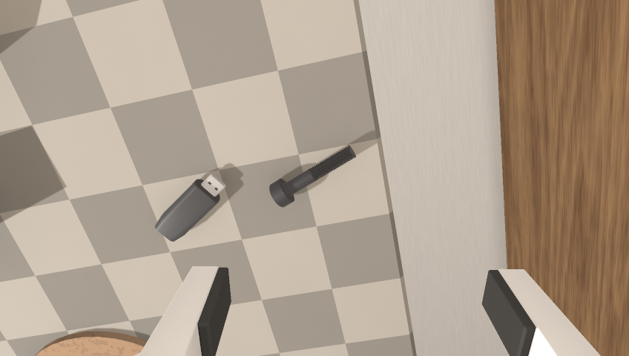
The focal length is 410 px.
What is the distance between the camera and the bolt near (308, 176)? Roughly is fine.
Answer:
17 centimeters
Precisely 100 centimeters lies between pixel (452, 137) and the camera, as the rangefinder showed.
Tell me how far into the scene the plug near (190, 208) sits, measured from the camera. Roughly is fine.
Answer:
18 centimeters
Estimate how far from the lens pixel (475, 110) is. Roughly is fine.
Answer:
97 centimeters
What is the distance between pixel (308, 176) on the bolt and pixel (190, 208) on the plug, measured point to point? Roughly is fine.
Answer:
5 centimeters
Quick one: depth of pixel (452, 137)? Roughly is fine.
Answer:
100 centimeters
